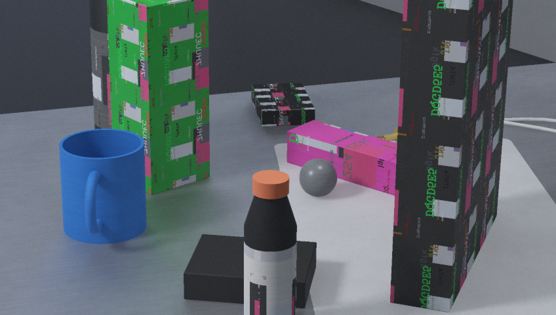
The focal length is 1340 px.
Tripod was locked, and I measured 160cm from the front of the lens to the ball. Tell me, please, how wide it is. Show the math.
Depth ≈ 160.0 cm (your figure)
Opposite edges: (299, 177), (336, 177)
Apparent span = 336 - 299 = 37 px
True span = depth · apparent span / focal length = 160.0 · 37 / 1340 = 4.4 cm
